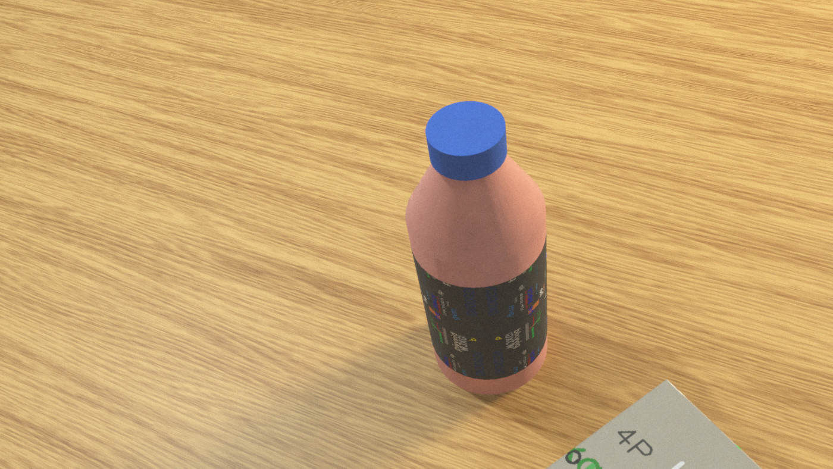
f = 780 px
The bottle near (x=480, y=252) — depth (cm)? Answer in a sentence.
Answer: That's 30.5 centimetres.
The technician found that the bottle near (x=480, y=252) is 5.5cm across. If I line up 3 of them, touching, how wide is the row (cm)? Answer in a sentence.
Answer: Going by the figure you gave, it's 16.5 centimetres.
